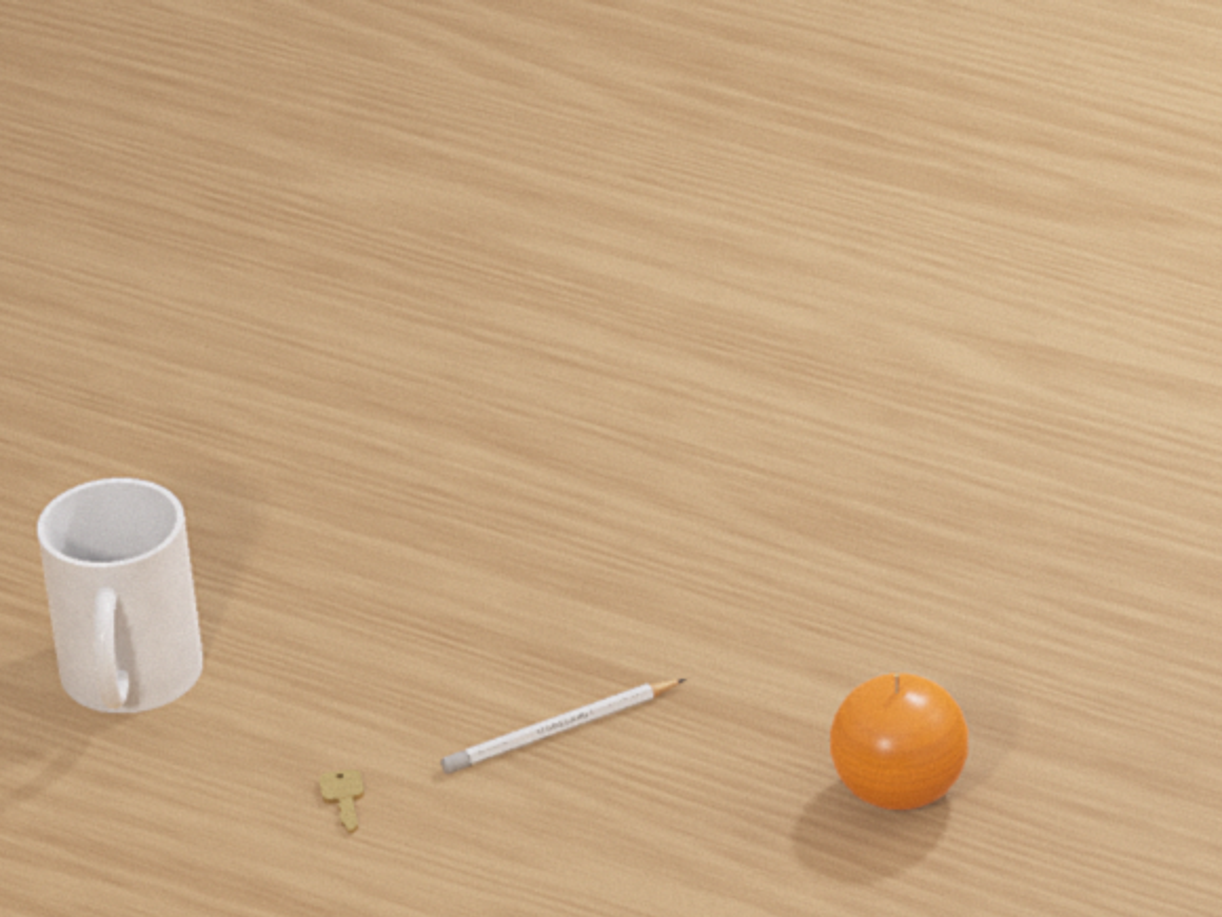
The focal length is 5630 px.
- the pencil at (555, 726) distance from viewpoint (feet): 9.1
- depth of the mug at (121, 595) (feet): 9.1
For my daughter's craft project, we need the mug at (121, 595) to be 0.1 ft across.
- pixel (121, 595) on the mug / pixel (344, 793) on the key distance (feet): 0.5
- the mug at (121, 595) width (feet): 0.2
